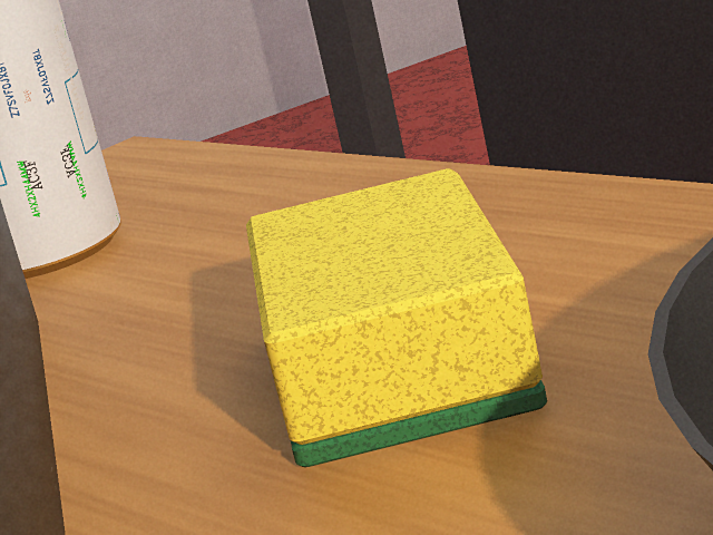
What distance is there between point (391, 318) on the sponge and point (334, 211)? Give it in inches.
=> Roughly 3.4 inches in a straight line.
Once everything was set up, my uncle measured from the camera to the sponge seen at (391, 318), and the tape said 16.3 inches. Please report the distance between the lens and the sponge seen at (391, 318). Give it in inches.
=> You said it's 16.3 inches.
